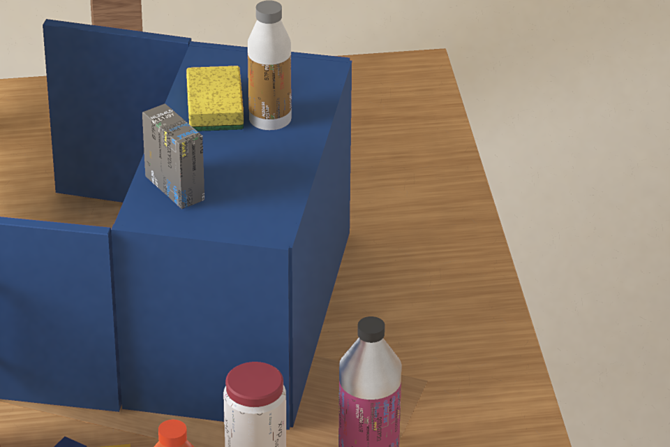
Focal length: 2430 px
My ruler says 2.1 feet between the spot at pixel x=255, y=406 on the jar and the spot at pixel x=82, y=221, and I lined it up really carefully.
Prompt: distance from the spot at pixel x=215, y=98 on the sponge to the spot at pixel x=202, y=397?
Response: 1.3 feet

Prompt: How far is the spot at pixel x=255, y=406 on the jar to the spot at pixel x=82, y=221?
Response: 2.1 feet

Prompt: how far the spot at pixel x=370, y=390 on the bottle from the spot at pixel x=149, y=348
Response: 1 foot

